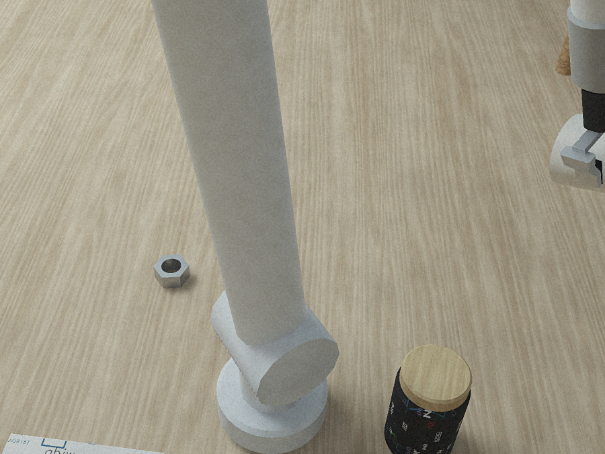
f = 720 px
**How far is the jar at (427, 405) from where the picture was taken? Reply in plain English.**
The camera sees the jar at (427, 405) at a depth of 553 mm.

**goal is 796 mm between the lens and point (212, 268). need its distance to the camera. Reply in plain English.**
Measured from the camera, point (212, 268) is 777 mm away.

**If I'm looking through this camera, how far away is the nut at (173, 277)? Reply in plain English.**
The depth at the nut at (173, 277) is 743 mm.

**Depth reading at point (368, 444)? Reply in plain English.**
The depth at point (368, 444) is 632 mm.

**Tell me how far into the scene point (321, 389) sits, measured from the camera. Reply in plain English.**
The distance from the camera to point (321, 389) is 630 mm.

